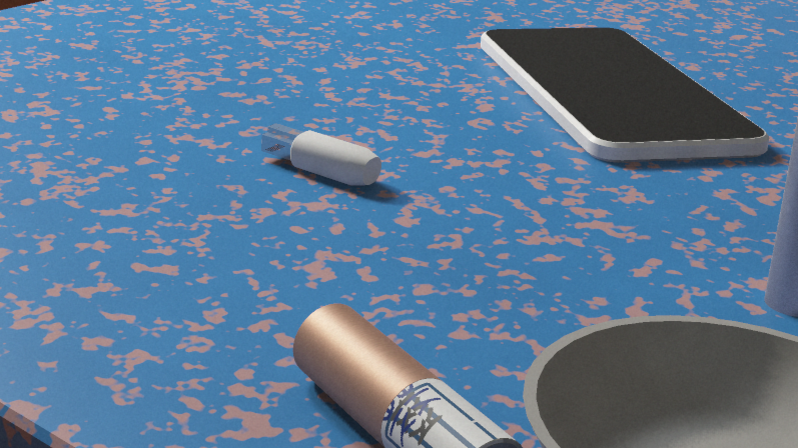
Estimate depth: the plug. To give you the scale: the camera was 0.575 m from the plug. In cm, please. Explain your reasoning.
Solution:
Depth = 57.5 cm (given)
So the depth is 57.5 cm.
